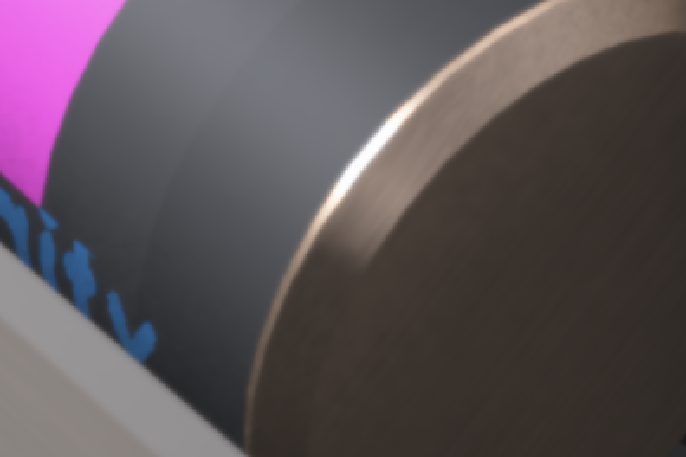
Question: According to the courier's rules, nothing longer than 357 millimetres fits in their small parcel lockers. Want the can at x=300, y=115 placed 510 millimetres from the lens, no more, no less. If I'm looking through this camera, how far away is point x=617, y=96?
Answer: about 351 millimetres

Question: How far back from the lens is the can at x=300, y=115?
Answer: about 344 millimetres

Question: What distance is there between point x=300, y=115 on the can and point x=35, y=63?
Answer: about 36 millimetres

